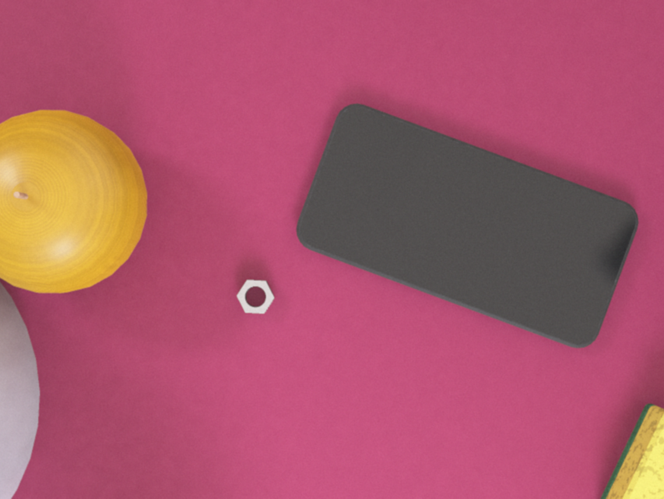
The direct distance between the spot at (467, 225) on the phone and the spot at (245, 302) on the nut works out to 0.116 metres.
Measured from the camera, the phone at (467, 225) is 0.447 metres away.
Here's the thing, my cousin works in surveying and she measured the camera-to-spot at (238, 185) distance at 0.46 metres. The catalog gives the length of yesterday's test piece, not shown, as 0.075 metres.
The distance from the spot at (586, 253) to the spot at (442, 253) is 0.072 metres.
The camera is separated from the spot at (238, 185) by 0.46 metres.
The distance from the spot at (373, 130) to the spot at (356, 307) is 0.09 metres.
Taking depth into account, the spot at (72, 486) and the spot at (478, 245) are 0.239 metres apart.
